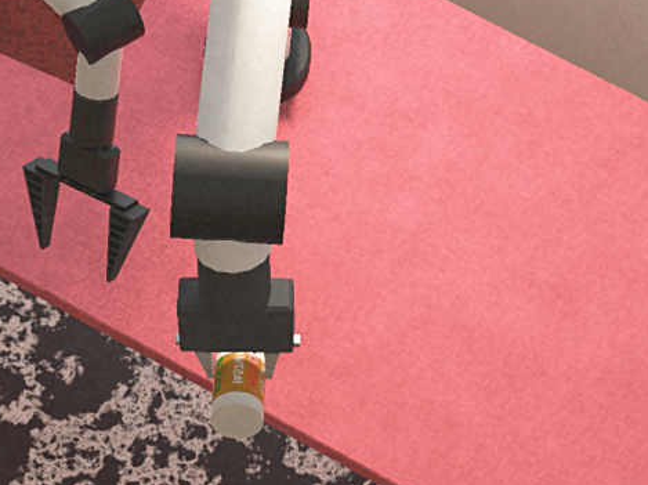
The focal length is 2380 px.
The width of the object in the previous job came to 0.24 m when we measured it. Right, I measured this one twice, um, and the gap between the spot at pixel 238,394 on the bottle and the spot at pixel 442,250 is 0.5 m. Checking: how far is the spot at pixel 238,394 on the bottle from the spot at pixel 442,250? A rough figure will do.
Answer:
0.5 m
